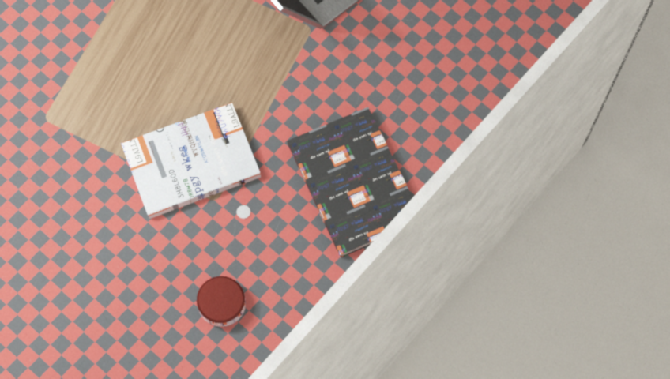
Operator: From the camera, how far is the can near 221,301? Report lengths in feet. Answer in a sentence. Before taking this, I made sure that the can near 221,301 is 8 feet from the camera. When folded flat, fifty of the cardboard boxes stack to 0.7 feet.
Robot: No need to estimate: it's 8 feet.
